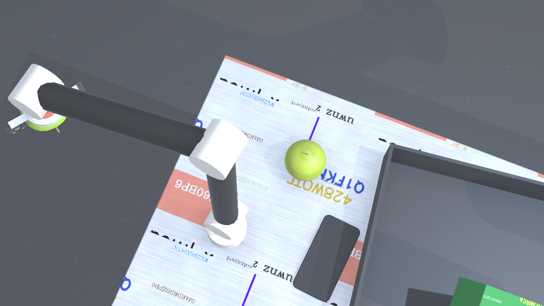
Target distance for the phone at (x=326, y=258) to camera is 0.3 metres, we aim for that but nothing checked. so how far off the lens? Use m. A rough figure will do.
Approx. 1.4 metres
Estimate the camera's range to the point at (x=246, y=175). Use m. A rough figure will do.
Approx. 1.4 metres
